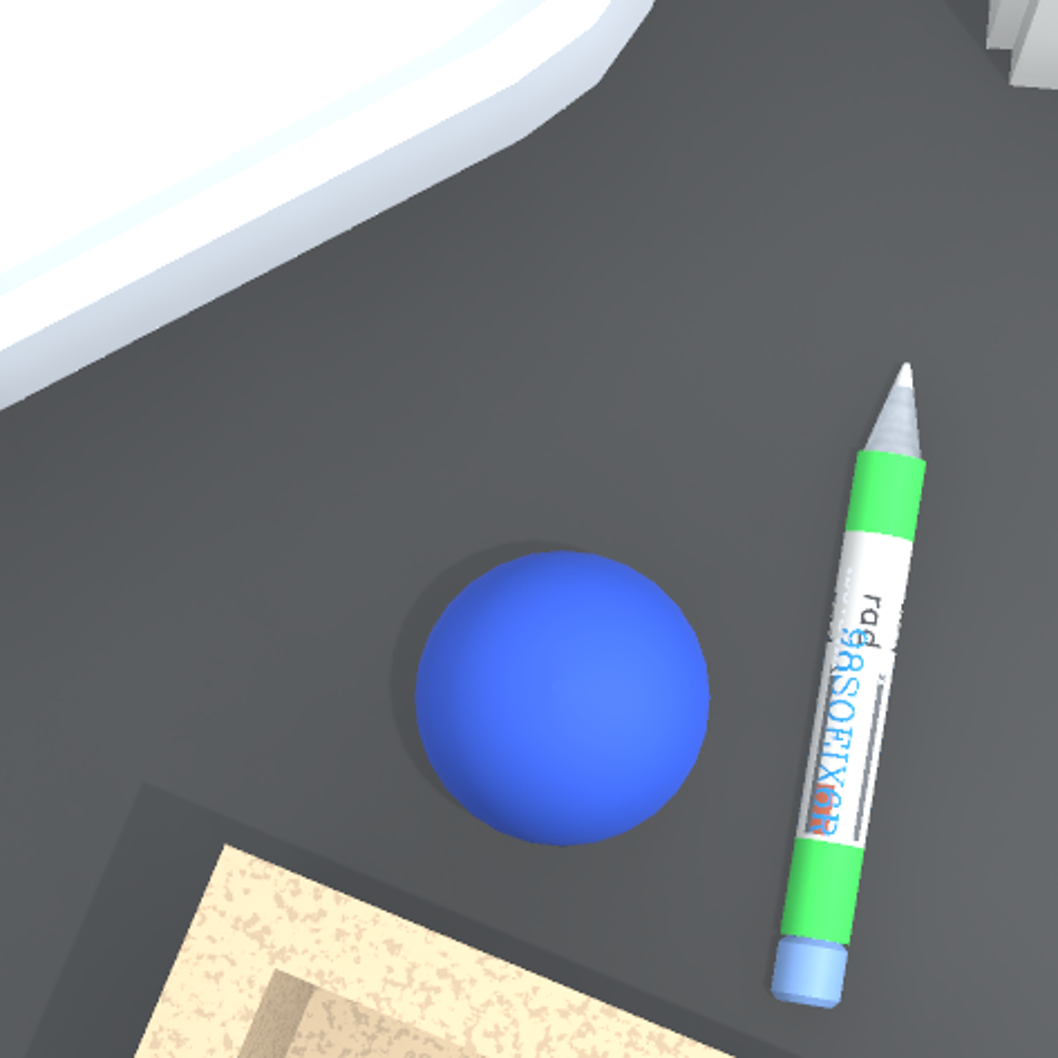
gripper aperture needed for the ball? 37 mm
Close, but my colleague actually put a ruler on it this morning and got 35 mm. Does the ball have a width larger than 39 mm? No
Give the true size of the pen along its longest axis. 80 mm
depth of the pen 597 mm
